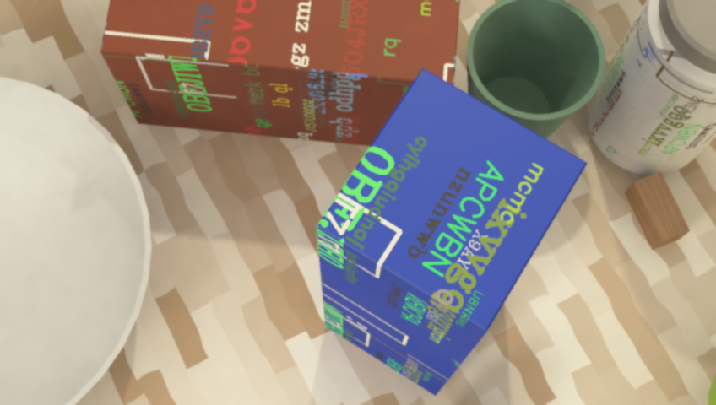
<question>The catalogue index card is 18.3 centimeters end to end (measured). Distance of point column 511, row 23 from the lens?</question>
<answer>52.5 centimeters</answer>
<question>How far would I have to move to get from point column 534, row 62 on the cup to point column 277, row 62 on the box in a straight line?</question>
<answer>15.8 centimeters</answer>
